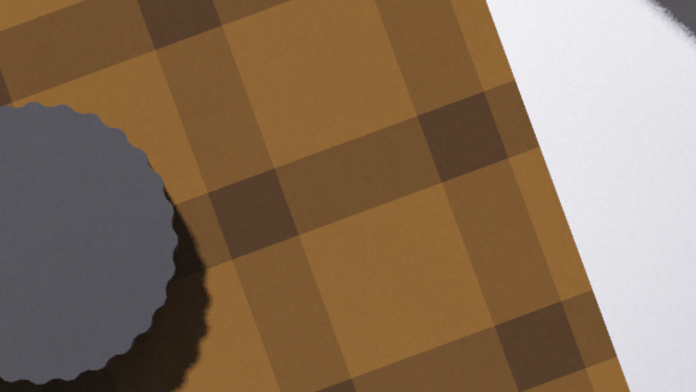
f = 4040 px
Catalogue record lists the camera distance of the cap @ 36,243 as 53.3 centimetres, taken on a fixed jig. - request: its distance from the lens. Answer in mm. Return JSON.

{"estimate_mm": 533}

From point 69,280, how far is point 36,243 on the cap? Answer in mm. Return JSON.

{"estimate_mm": 7}

